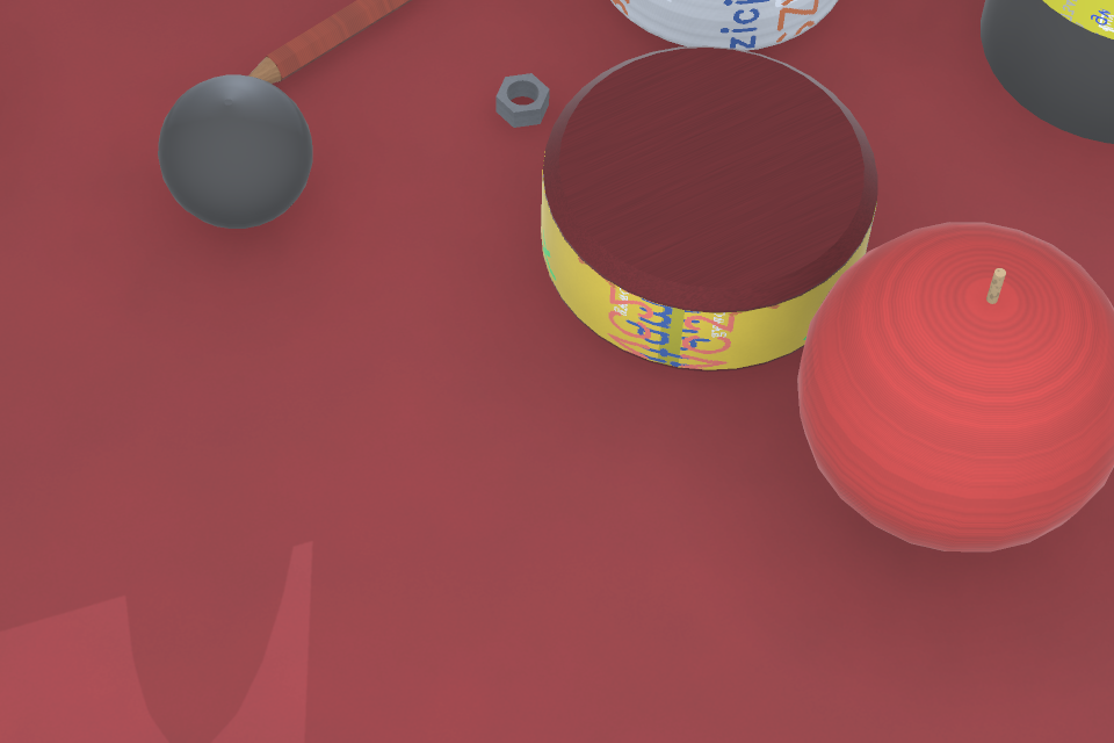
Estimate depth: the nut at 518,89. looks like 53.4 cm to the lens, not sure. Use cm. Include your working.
Actual span ≈ 1.4 cm
Edges: (497, 100), (548, 100)
Span in pixels = 548 - 497 = 51 px
Focal length ≈ 2290 px
Distance from the camera = focal length * actual span / span in pixels = 2290 * 1.4 / 51 = 62.9 cm
